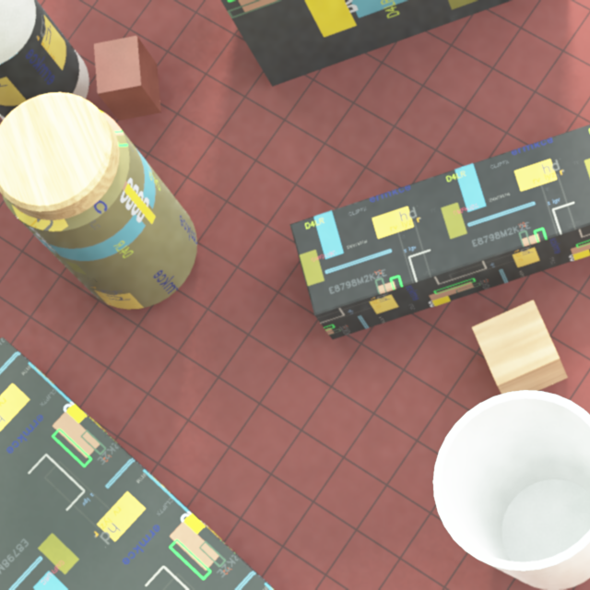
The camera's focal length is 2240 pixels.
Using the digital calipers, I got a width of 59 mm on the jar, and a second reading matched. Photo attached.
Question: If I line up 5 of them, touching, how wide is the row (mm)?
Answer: Going by the figure you gave, it's 295 mm.

